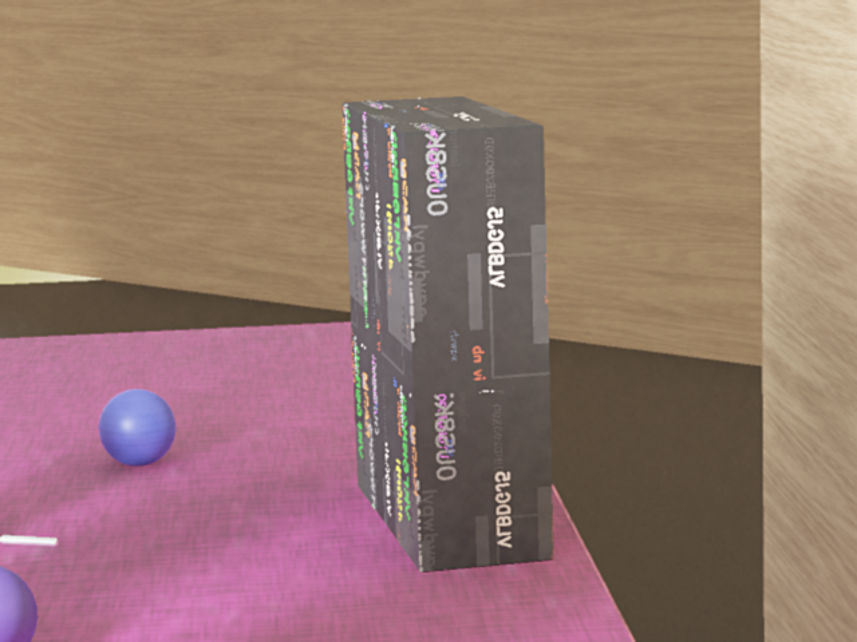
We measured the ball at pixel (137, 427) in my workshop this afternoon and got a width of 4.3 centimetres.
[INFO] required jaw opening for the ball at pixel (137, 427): 4.3 centimetres
